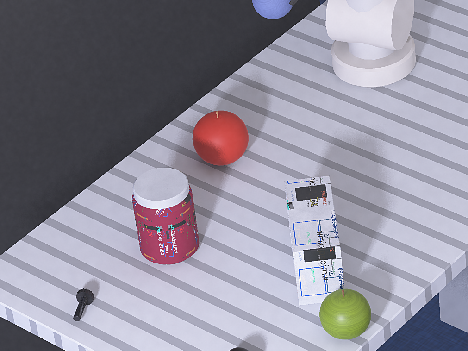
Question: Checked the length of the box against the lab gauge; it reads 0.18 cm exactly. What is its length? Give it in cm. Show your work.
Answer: 0.18 cm can't be right, so I'll go by the picture.
Distance from the camera ~ 322.8 cm
Edge pixels: (307, 178), (322, 301)
Span in the image = sqrt((322 - 307)**2 + (301 - 178)**2) = 124 px
Focal length ~ 2390 px
Real span = distance from the camera * span in the image / focal length = 322.8 * 124 / 2390 = 16.7 cm
